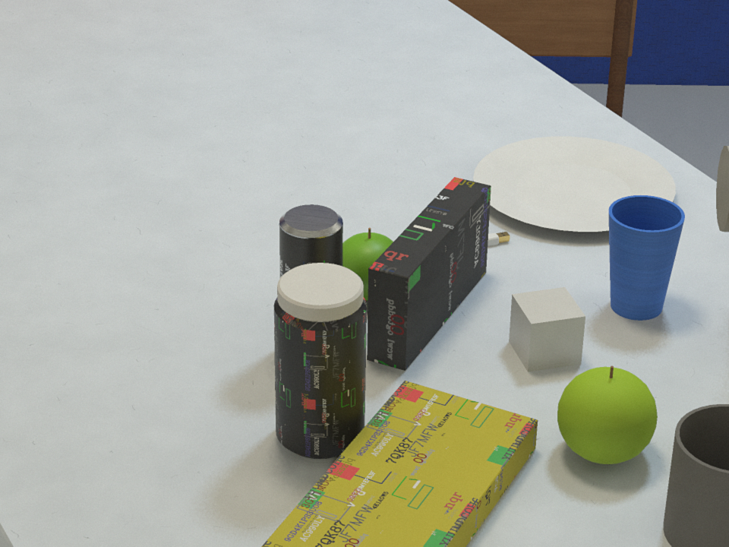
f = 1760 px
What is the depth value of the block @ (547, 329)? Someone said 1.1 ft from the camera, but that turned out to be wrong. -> 4.9 ft
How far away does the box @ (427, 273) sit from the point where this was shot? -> 4.9 ft
